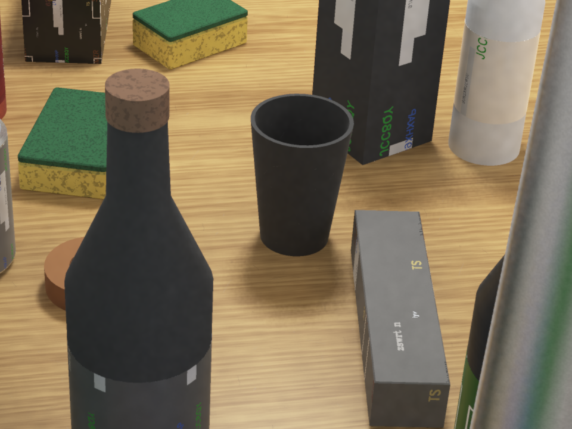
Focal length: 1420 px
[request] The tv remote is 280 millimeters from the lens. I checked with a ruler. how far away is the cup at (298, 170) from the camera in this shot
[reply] about 1005 millimeters
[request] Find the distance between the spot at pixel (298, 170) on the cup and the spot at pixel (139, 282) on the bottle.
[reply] about 331 millimeters
